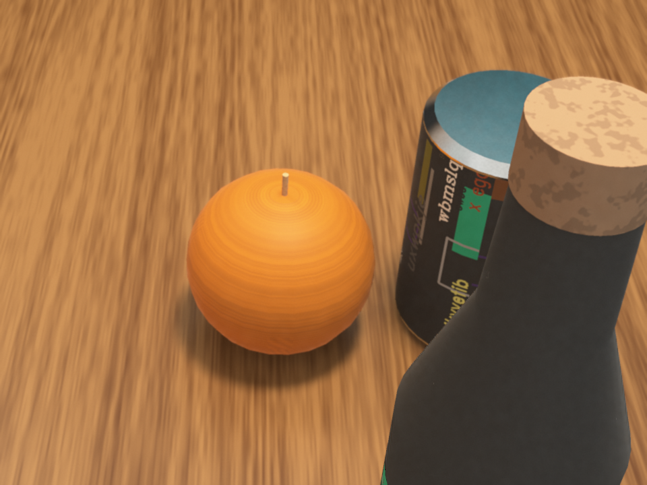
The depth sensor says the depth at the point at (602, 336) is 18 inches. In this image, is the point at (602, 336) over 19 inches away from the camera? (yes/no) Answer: no
